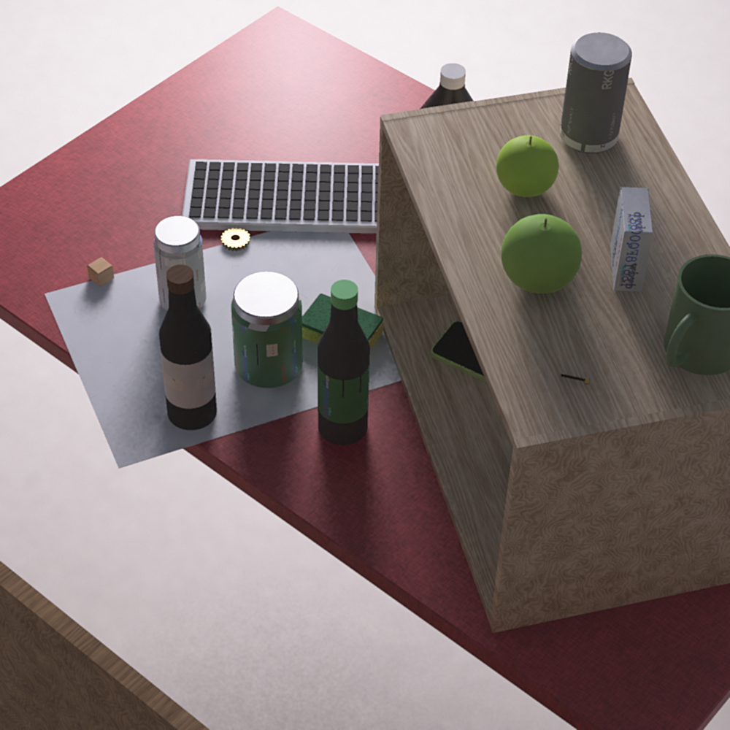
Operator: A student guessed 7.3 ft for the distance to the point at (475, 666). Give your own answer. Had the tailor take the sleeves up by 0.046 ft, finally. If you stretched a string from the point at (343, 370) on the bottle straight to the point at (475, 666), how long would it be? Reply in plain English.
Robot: Straight-line distance, the point at (343, 370) on the bottle to the point at (475, 666): 3.2 ft.
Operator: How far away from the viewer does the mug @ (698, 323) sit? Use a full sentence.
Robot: Measured from the camera, the mug @ (698, 323) is 5.2 ft away.
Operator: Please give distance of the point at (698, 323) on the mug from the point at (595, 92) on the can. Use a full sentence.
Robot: From the point at (698, 323) on the mug to the point at (595, 92) on the can it is 1.1 ft.
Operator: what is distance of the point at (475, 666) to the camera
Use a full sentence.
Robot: In camera coordinates, the point at (475, 666) has a depth of 8.8 ft.
